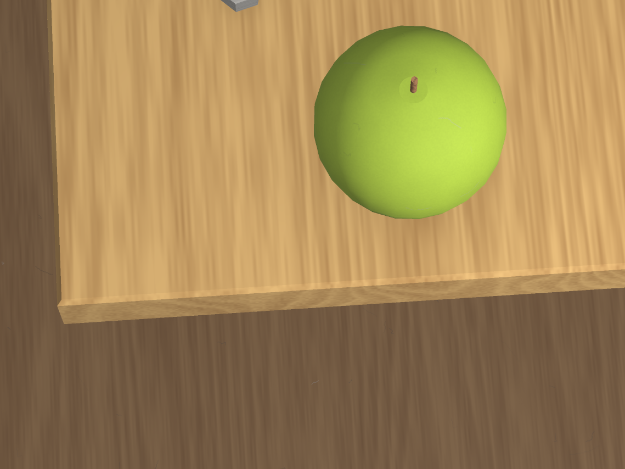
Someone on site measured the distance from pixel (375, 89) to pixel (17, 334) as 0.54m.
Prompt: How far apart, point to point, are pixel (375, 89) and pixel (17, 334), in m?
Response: 0.54m.

